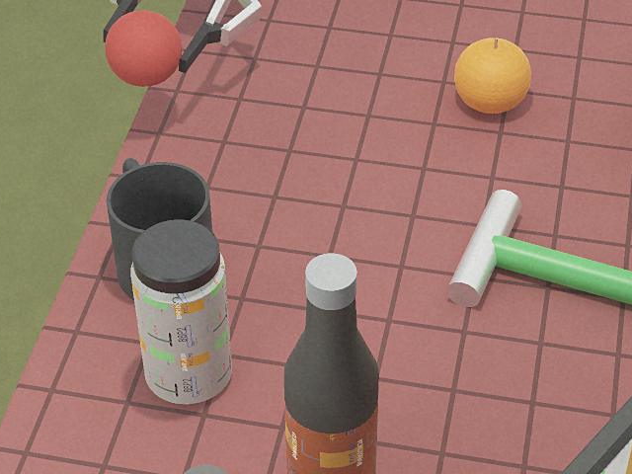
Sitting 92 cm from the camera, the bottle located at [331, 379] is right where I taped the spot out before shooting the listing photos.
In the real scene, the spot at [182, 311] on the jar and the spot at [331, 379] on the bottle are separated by 15.3 cm, point to point.
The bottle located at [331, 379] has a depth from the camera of 92 cm.
